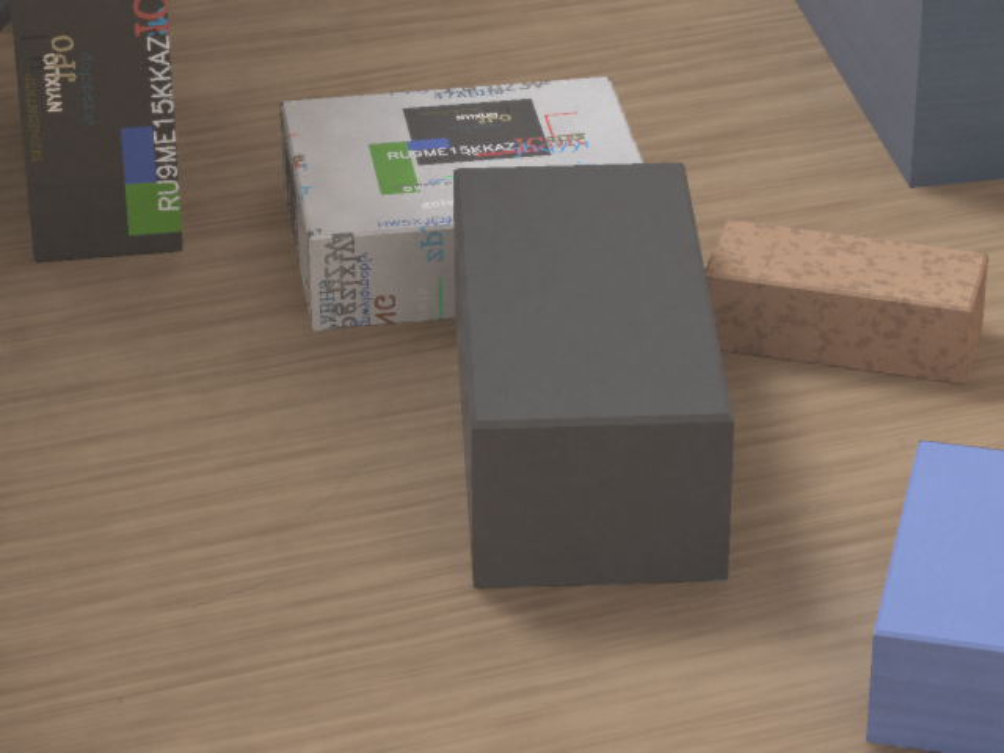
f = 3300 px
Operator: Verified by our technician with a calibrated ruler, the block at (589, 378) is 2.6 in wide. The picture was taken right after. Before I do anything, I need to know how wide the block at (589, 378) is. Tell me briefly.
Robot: That's given as 2.6 in.
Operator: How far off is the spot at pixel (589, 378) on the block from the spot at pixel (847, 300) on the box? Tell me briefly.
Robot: Straight line: 4.5 in.
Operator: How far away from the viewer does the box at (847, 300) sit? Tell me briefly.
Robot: 35.5 in from the camera.
